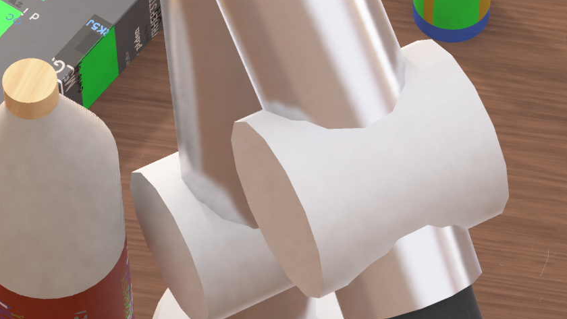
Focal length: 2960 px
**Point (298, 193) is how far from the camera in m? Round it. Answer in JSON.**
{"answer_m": 1.5}

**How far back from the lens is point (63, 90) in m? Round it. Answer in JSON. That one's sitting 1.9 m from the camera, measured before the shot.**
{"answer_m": 1.9}

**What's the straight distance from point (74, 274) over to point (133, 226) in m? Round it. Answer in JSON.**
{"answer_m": 0.2}

